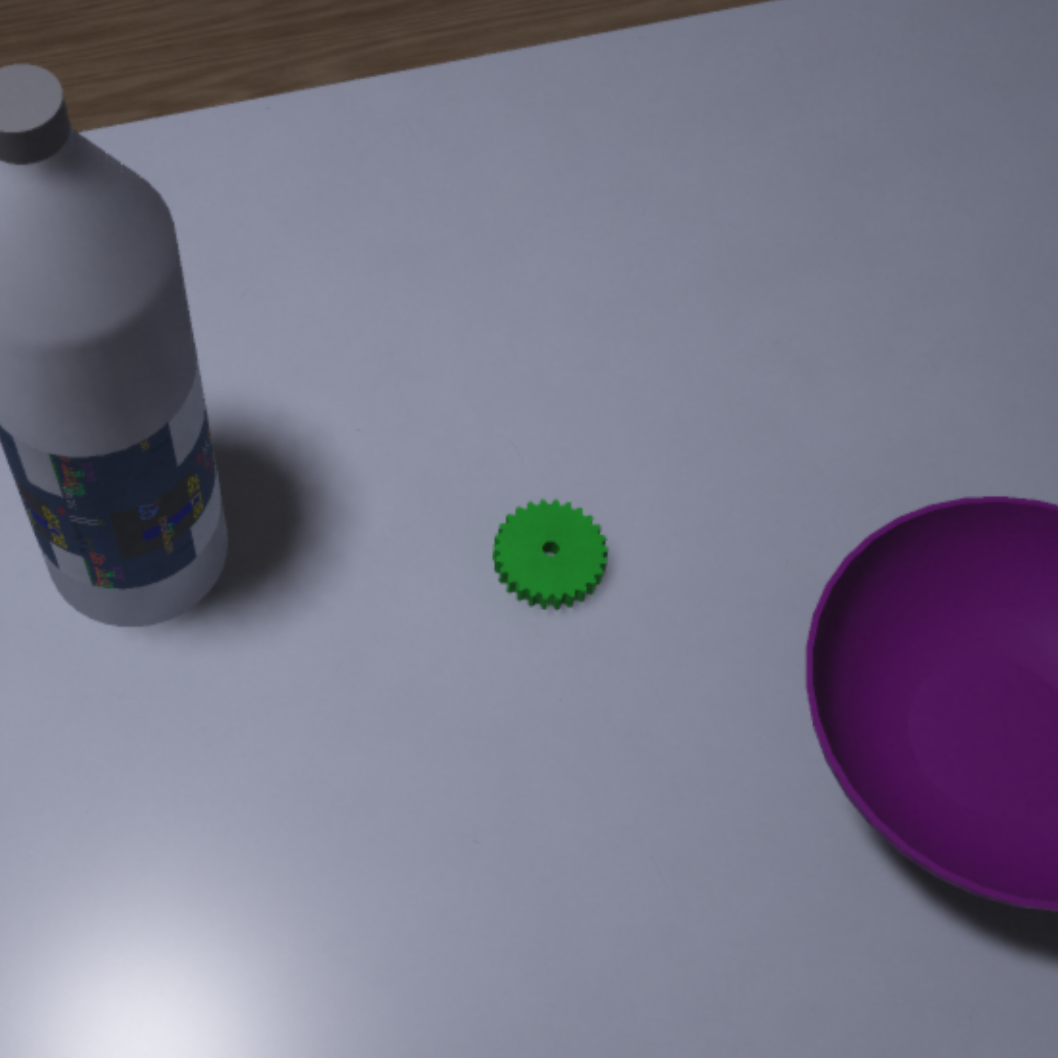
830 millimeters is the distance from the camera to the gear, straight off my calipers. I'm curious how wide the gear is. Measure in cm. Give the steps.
Depth = 83.0 cm (given)
Edges: (493, 553), (606, 553)
Apparent size = 606 - 493 = 113 px
Focal length ≈ 1740 px
Physical size = depth * apparent size / focal length = 83.0 * 113 / 1740 = 5.4 cm
